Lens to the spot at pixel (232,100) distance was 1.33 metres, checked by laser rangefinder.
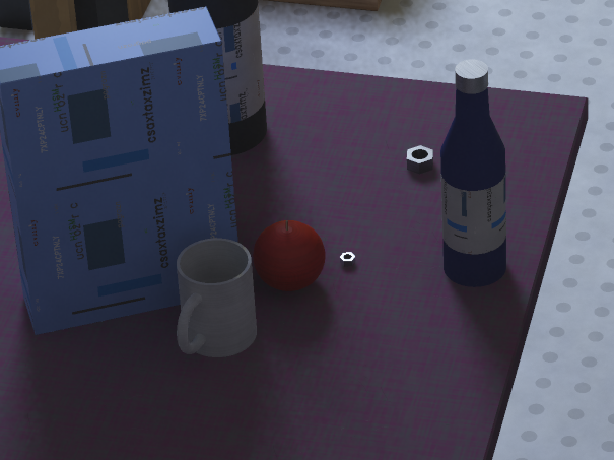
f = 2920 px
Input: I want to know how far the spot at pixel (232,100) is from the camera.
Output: 1.33 metres.
